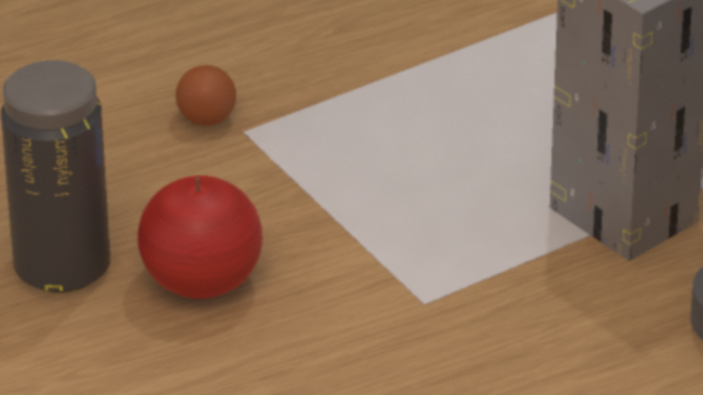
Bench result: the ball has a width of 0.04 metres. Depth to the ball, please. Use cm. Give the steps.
Actual size ≈ 4.0 cm (as stated)
Edges: (176, 95), (235, 95)
Apparent size = 235 - 176 = 59 px
Focal length ≈ 3240 px
Depth = focal length × actual size / apparent size = 3240 × 4.0 / 59 = 219.7 cm
